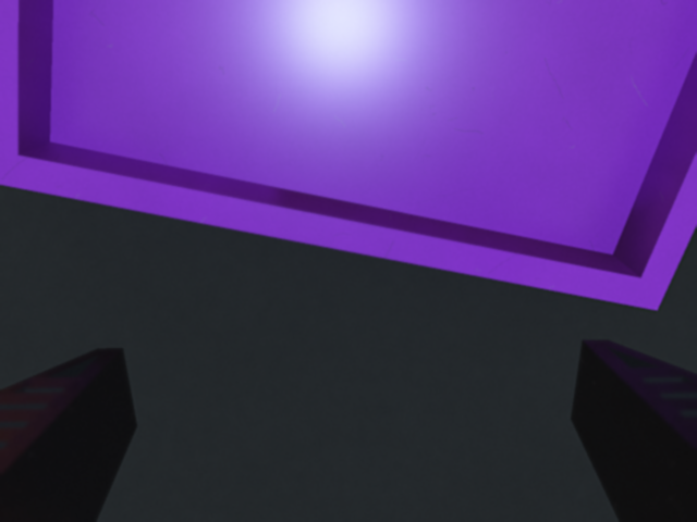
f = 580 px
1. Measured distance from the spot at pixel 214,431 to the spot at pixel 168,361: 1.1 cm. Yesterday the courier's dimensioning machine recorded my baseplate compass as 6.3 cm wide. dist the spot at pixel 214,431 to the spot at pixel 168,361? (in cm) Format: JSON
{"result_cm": 1.1}
